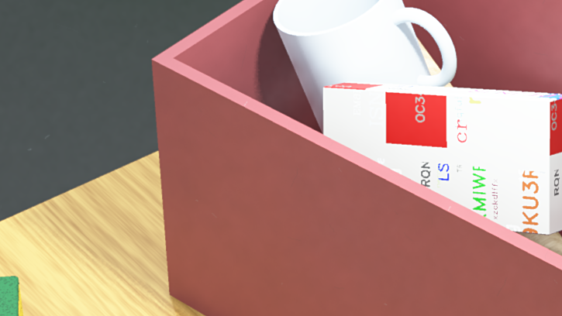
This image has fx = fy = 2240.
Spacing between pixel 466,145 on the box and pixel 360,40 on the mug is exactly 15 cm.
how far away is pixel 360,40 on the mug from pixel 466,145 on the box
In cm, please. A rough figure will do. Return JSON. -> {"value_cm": 15}
